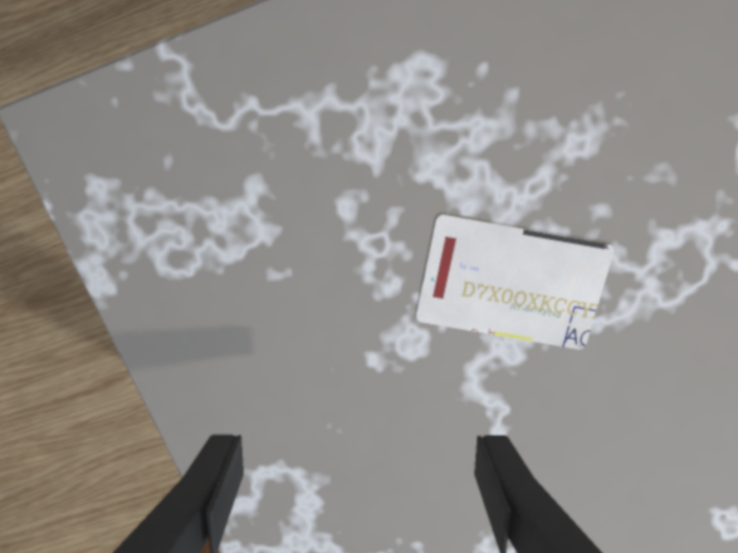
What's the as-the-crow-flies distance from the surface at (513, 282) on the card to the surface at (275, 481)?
Roughly 165 millimetres.
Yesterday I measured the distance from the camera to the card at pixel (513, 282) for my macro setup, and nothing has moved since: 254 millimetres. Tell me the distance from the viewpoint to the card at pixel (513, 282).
It's 254 millimetres away.
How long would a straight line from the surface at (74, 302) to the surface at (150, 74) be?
I get 921 millimetres.
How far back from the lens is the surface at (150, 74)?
The depth is 234 millimetres.
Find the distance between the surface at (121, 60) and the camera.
It's 233 millimetres away.
